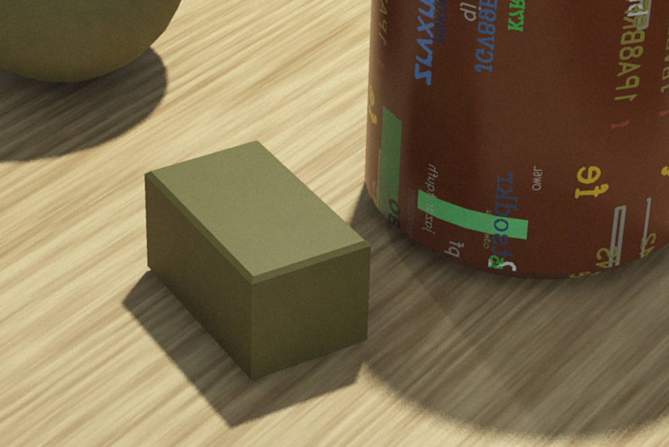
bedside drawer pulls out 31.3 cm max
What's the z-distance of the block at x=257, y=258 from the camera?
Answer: Roughly 43.3 cm from the viewpoint.
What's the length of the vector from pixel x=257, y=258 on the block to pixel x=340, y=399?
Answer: approx 3.5 cm
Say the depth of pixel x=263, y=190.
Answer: It's 45.5 cm away.
